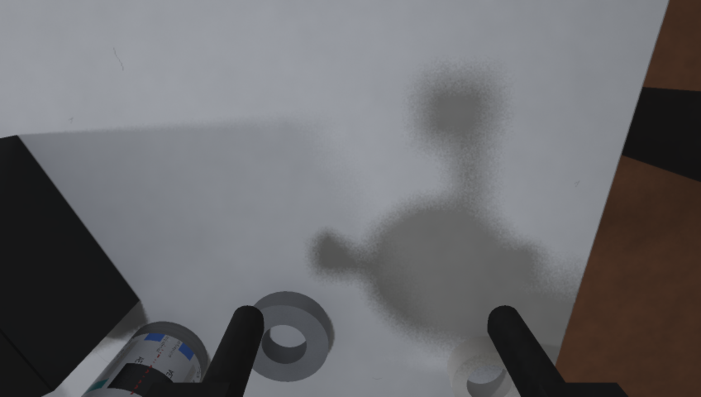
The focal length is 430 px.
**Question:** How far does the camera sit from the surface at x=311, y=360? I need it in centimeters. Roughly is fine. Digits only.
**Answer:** 31

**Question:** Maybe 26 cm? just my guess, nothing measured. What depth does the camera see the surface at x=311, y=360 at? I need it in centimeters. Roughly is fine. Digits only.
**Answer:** 31

